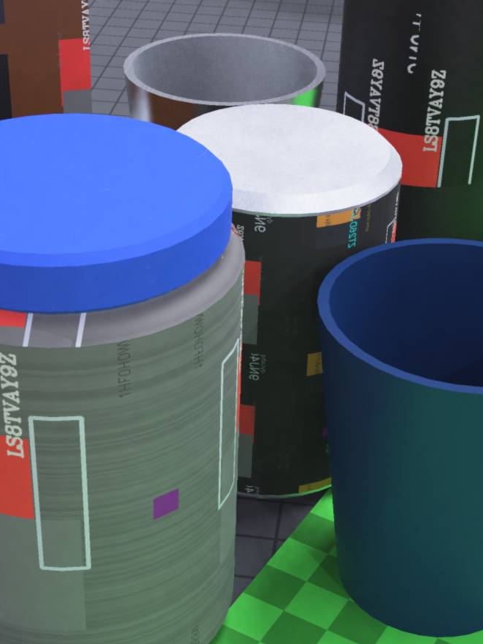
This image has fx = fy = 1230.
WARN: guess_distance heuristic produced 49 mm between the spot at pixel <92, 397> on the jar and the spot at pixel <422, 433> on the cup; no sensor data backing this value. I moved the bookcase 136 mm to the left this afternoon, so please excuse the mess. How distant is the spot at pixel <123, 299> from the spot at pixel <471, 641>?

It comes to 157 mm.

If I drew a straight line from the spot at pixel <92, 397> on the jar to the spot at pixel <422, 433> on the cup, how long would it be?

Straight line: 85 mm.

